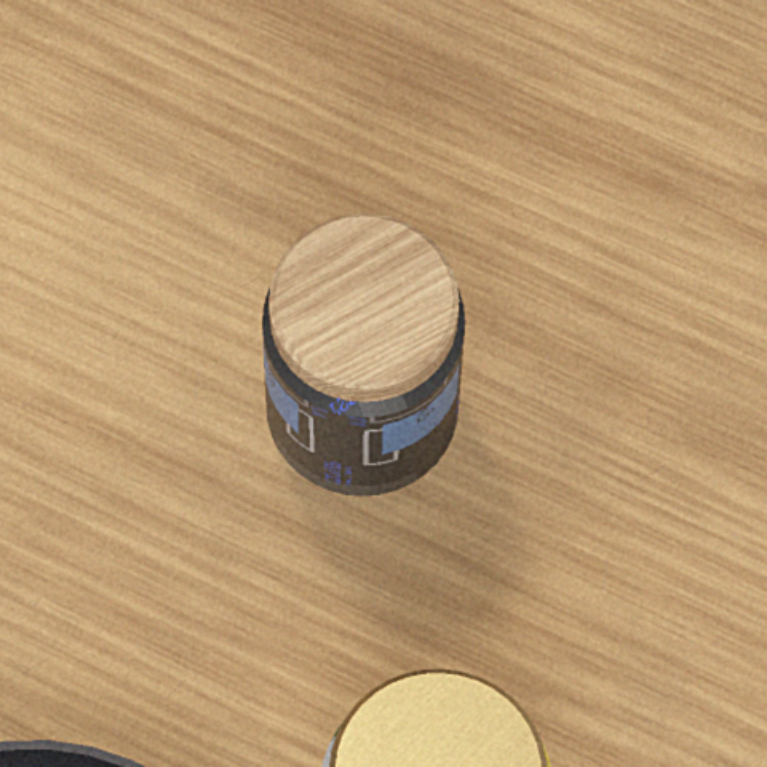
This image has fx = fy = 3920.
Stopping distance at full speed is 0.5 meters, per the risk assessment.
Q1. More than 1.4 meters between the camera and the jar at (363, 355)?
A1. No

